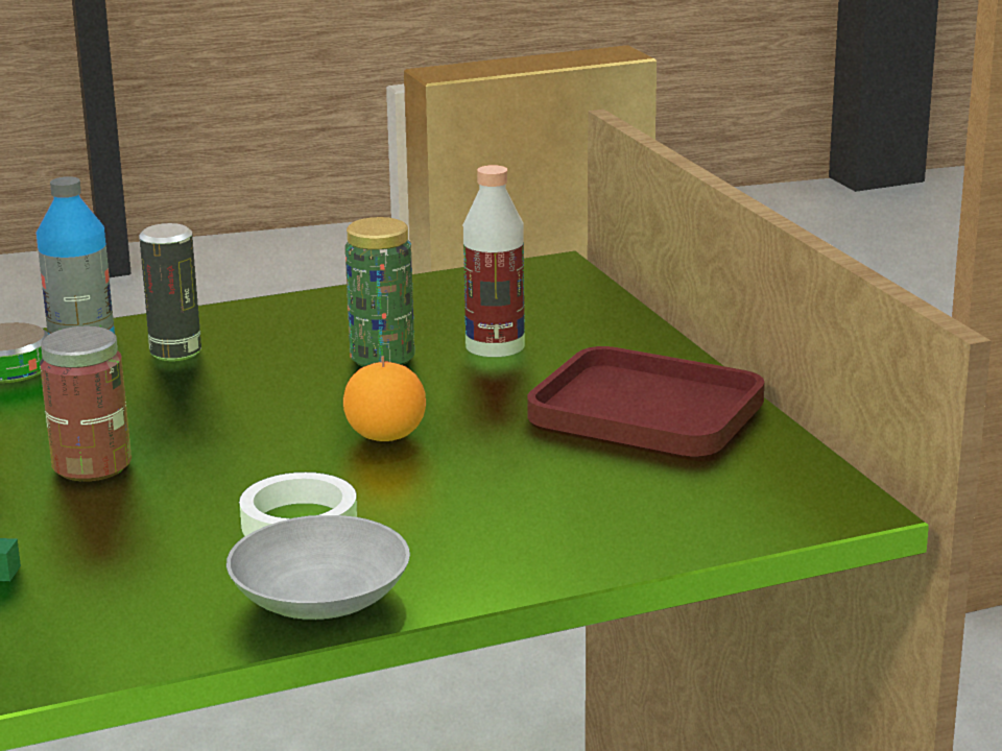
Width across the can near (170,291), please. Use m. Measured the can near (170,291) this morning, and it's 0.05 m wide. 0.05 m
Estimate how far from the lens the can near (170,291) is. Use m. Approximately 1.86 m
